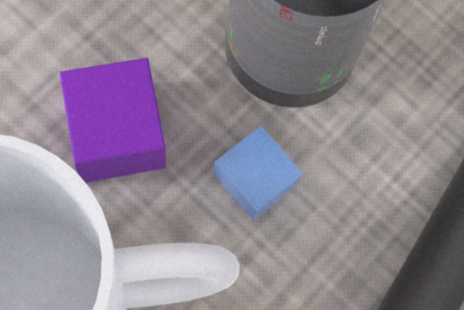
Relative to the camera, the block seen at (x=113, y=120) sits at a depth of 342 mm.
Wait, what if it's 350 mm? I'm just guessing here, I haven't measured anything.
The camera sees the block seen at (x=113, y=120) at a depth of 342 mm.
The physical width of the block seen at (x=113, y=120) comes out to 31 mm.
